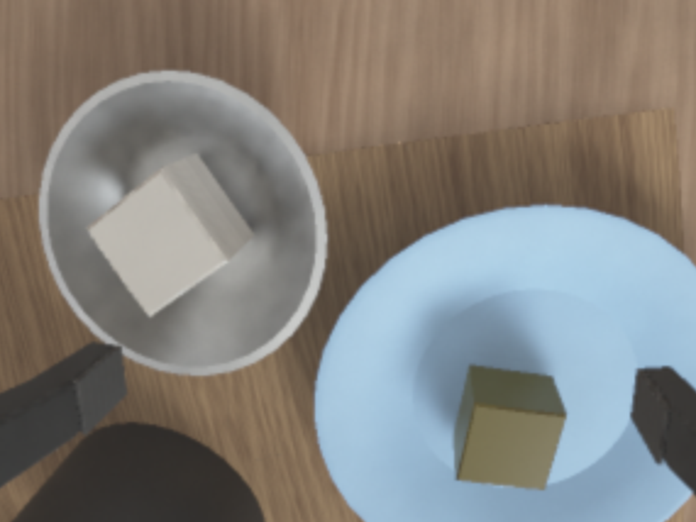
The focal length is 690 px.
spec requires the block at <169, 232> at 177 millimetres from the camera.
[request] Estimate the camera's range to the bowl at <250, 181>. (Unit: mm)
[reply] about 225 millimetres
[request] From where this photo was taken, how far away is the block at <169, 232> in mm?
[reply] about 197 millimetres
